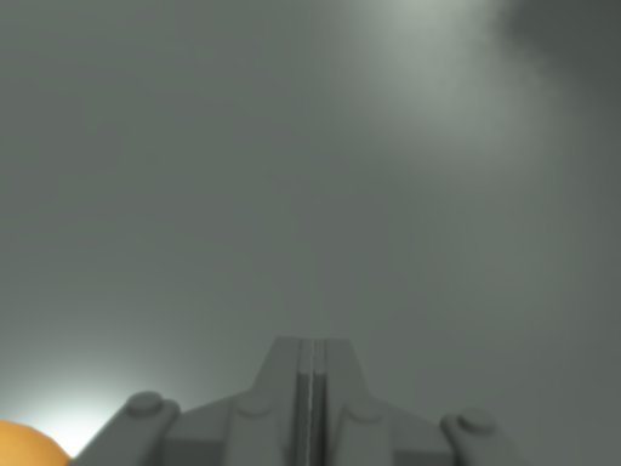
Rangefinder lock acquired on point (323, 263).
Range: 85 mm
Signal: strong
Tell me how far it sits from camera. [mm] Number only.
85
